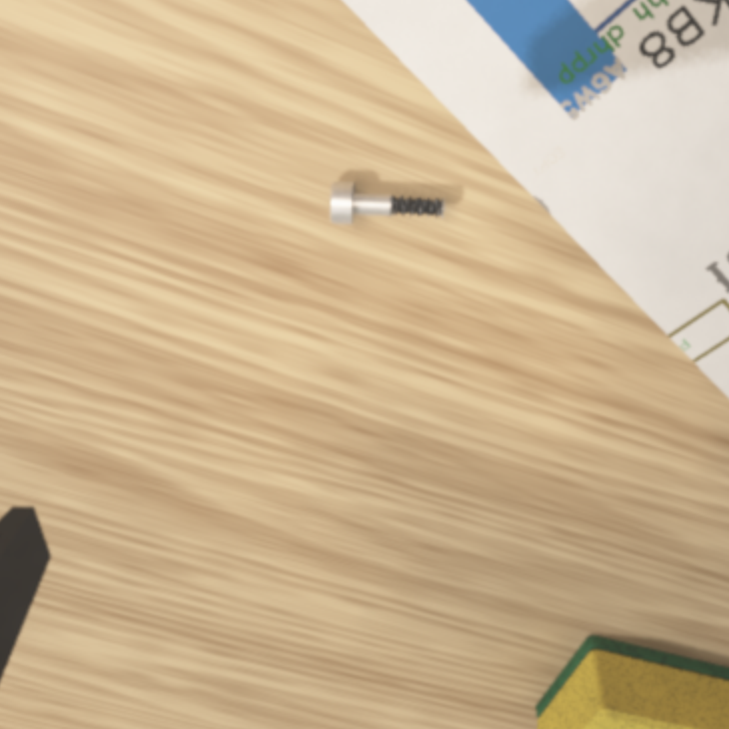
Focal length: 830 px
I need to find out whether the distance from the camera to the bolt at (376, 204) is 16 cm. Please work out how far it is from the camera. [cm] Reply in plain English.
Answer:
The depth at the bolt at (376, 204) is 22 cm.
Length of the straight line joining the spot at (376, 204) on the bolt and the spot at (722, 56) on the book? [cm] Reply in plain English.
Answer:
From the spot at (376, 204) on the bolt to the spot at (722, 56) on the book it is 9 cm.
